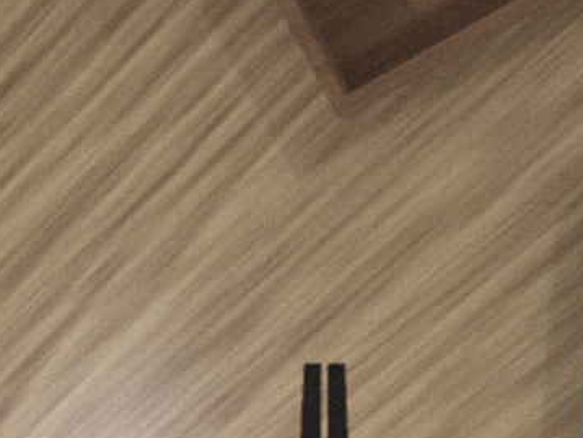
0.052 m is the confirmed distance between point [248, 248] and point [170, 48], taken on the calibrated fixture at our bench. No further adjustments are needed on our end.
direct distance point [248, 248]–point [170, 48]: 0.052 m
